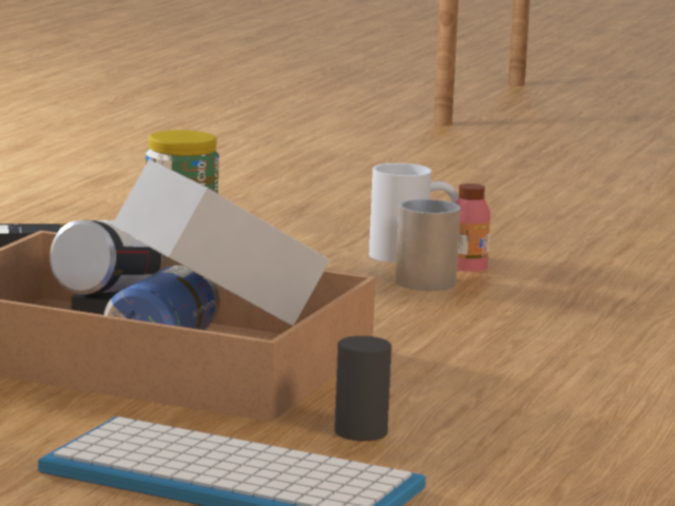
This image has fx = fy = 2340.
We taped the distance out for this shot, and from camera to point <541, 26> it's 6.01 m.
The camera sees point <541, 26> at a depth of 6.01 m.
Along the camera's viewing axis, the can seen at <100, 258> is 3.12 m out.
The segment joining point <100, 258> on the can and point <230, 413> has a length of 0.35 m.
